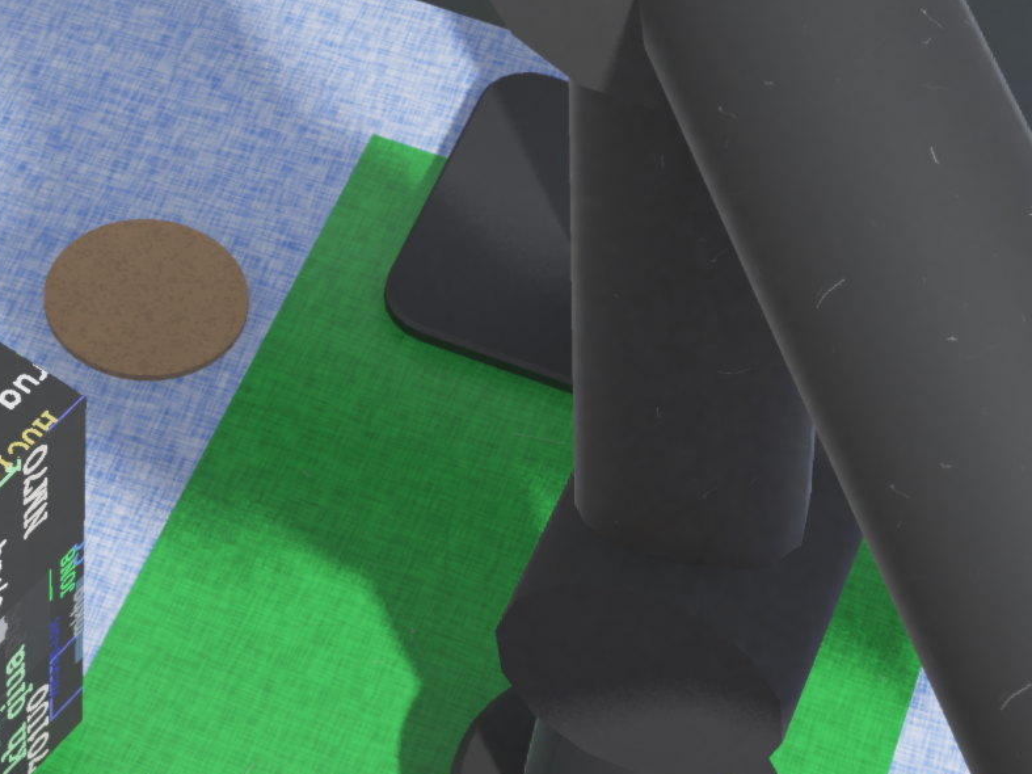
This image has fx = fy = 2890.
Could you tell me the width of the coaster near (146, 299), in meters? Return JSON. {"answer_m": 0.09}
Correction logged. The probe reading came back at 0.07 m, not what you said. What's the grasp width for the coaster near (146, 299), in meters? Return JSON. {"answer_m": 0.07}
